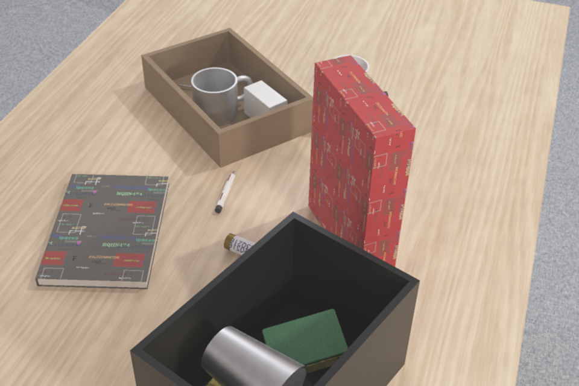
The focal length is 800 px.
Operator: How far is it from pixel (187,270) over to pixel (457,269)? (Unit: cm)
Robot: approx. 41.8 centimeters
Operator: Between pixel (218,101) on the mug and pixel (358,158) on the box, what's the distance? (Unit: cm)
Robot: approx. 45.1 centimeters
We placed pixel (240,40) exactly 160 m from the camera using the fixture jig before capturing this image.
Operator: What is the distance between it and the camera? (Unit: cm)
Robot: About 160.4 centimeters, going by the photo. Is 160 m a typo?
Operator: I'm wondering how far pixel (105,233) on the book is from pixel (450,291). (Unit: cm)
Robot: approx. 54.3 centimeters
